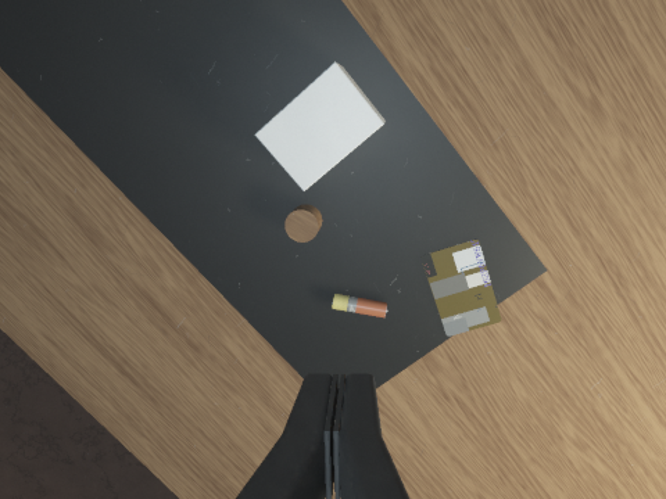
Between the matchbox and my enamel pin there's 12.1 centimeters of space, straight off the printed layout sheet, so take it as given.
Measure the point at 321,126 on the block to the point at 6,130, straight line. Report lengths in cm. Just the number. 29.1
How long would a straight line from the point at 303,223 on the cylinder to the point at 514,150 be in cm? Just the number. 19
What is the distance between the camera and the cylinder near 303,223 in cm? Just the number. 40.8
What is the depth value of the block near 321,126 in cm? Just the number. 35.2
